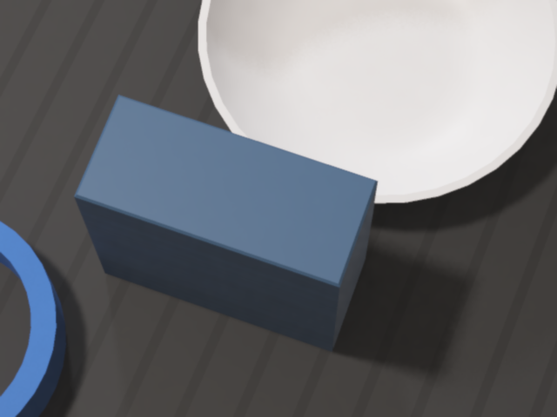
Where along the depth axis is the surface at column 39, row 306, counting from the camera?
50.5 centimeters
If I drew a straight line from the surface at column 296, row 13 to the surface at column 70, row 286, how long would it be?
14 centimeters
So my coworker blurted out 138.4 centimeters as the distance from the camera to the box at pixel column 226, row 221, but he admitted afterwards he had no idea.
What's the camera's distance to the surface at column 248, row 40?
55.5 centimeters
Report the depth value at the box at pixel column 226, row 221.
45.3 centimeters
